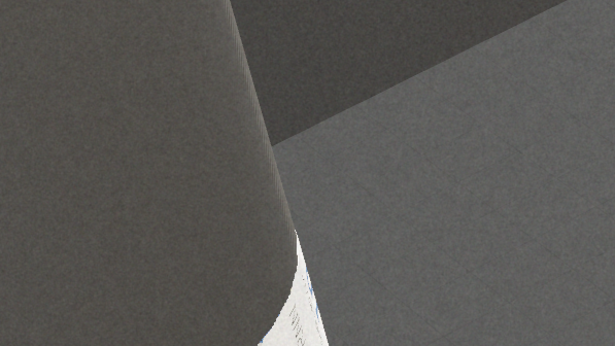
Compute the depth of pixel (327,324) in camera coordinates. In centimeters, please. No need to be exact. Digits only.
80
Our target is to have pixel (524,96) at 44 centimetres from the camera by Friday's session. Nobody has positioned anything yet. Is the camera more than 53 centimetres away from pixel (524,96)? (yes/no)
yes
